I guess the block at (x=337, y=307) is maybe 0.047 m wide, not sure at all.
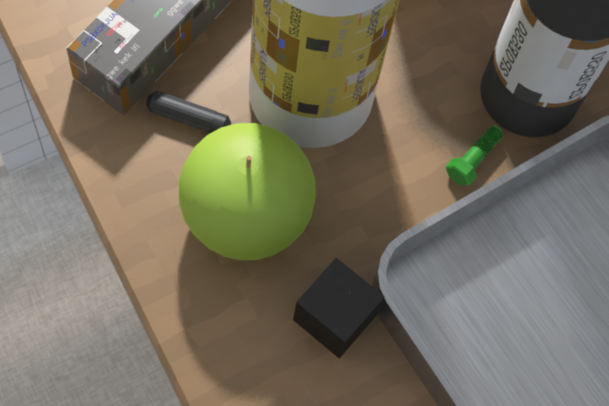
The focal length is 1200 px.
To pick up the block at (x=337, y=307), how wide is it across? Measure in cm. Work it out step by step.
Depth ≈ 64.3 cm
Edge pixels: (311, 285), (364, 329)
Size in pixels = √((364 − 311)² + (329 − 285)²) = 69 px
Physical size = depth × size in pixels / focal length = 64.3 × 69 / 1200 = 3.7 cm
